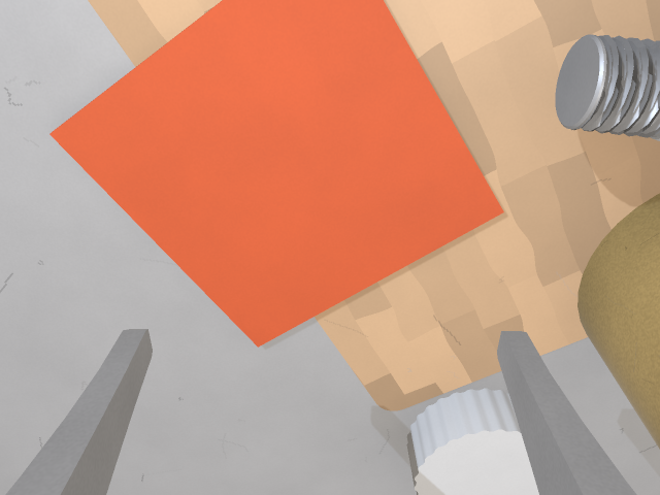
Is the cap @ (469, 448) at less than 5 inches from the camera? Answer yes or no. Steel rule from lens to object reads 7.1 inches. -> no
